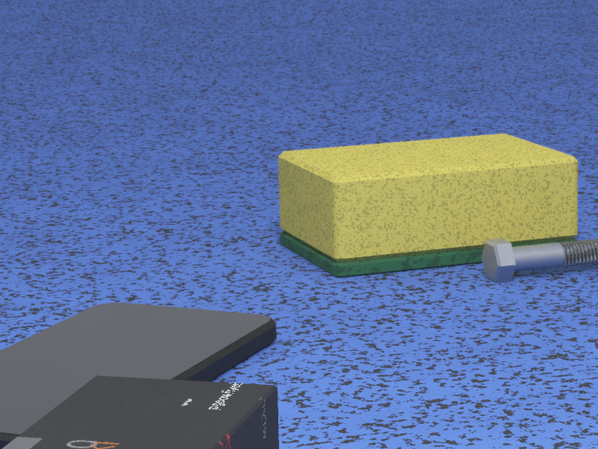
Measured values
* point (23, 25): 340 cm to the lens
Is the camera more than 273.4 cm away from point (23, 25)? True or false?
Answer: True
